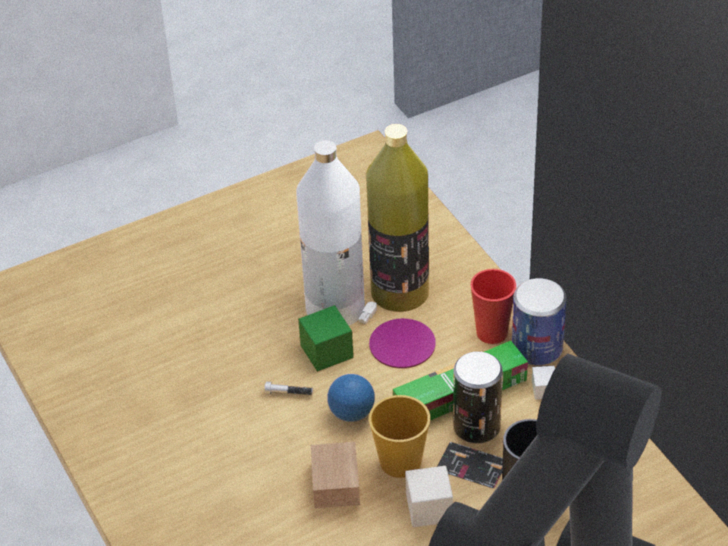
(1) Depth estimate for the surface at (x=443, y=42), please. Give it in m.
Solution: 4.21m
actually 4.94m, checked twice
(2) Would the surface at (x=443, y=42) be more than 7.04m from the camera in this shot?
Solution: no
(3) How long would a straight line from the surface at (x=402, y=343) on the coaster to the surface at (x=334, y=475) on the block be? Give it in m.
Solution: 0.34m
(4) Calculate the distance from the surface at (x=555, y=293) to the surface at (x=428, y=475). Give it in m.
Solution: 0.4m
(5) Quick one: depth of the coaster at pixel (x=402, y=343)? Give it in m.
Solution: 2.94m
